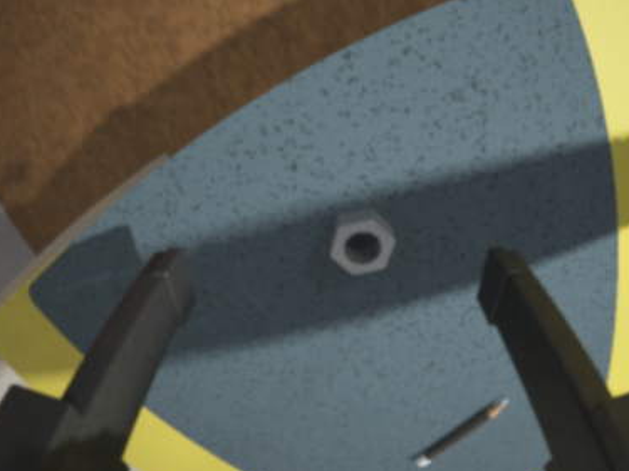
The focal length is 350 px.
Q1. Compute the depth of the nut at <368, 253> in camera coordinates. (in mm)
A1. Somewhere near 163 mm.

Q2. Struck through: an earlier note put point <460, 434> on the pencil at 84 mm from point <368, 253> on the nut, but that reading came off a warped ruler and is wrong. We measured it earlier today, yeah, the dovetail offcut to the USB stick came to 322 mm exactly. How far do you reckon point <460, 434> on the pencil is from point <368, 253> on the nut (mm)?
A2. My estimate is 205 mm.

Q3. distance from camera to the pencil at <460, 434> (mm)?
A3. Its depth is about 246 mm.

